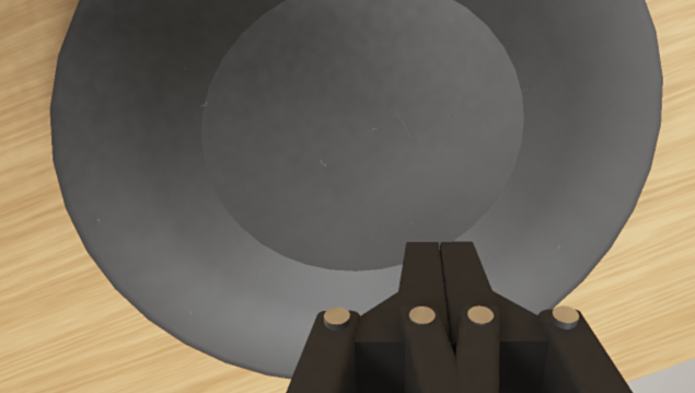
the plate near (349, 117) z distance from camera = 245 mm
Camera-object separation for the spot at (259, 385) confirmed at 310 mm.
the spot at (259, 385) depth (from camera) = 310 mm
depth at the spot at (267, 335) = 274 mm
